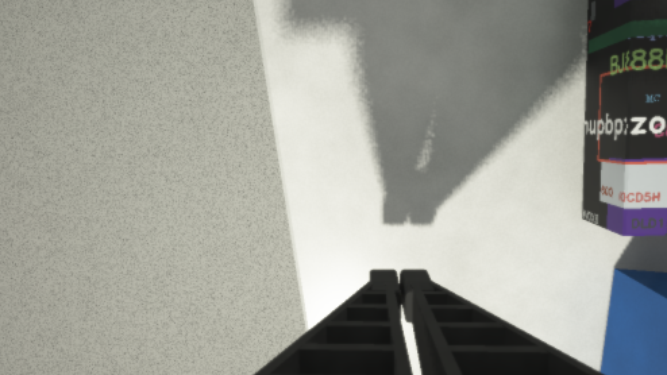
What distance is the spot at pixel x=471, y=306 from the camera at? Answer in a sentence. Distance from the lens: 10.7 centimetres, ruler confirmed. The range from the camera to the spot at pixel x=471, y=306 is 10.7 centimetres.
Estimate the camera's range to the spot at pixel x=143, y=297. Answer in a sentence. The range from the camera to the spot at pixel x=143, y=297 is 92.6 centimetres.
